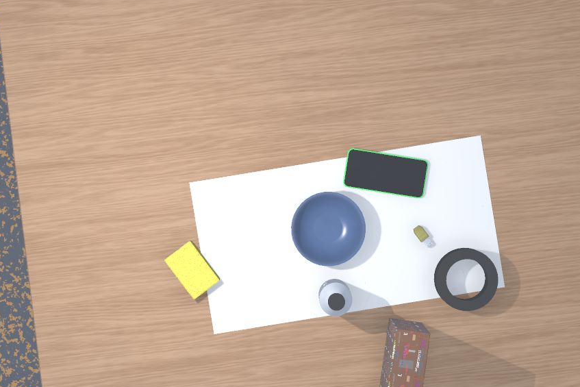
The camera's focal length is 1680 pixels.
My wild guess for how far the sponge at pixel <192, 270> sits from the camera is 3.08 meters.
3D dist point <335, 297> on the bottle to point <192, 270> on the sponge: 0.3 meters.
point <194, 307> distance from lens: 3.11 meters.
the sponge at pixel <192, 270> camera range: 3.07 meters.
